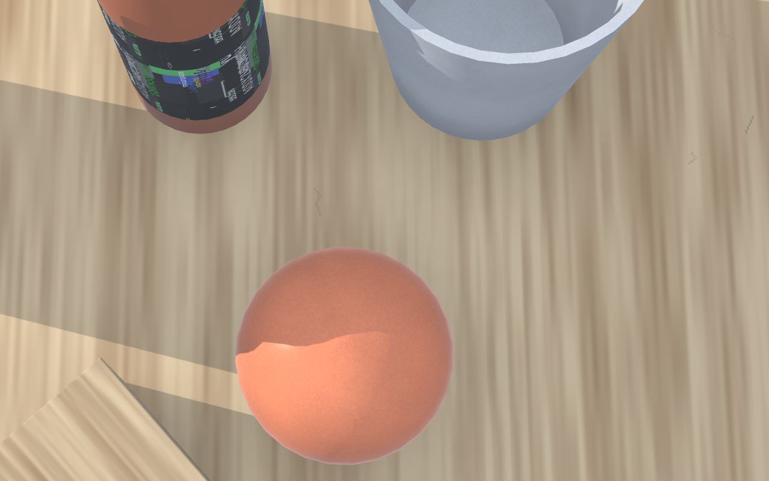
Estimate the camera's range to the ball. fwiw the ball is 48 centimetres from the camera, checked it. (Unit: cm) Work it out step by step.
Distance = 48.0 cm (your figure)
There's nothing to calculate: the depth is 48.0 cm.
